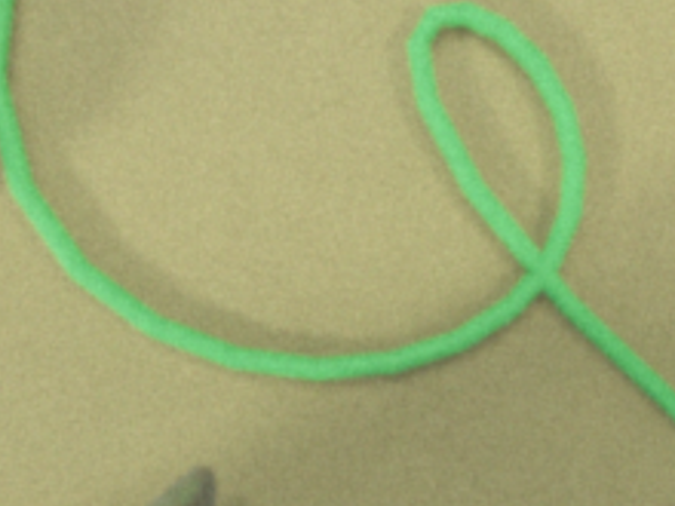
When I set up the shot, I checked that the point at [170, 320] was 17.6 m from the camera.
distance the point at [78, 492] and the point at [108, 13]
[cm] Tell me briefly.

About 8.6 cm apart.

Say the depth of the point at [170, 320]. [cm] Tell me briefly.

Roughly 17.6 cm. The 17.6 m figure must have the wrong number or unit.

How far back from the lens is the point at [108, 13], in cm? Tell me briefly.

It's 17.1 cm away.

